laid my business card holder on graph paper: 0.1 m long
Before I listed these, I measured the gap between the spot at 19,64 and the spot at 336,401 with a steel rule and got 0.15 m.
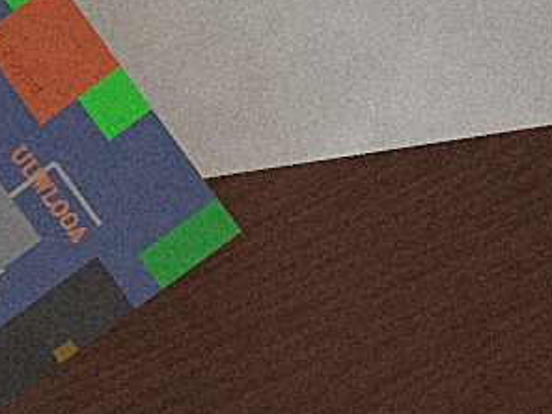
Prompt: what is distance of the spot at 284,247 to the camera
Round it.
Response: 0.24 m.

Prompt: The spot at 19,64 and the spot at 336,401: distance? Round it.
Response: 0.15 m.

